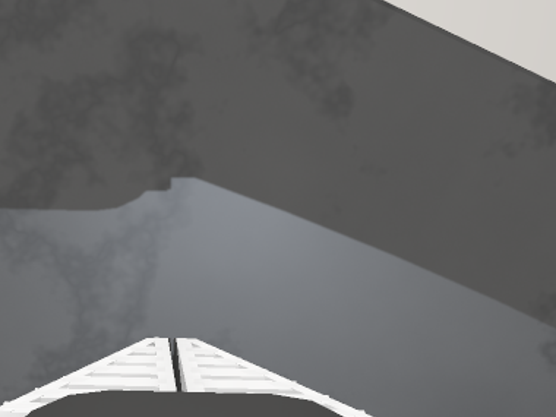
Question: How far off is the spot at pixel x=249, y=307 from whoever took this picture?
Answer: 0.29 m.

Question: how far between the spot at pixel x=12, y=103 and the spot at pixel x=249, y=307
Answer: 0.126 m.

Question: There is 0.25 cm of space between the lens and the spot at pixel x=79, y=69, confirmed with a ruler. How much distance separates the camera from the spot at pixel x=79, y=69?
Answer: That 0.25 cm doesn't fit this picture. I'd estimate 0.249 m.

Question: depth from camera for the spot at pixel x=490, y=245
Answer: 0.303 m.

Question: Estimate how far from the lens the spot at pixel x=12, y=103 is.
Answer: 0.247 m.

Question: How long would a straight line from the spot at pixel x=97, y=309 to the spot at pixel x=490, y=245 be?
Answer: 0.163 m.

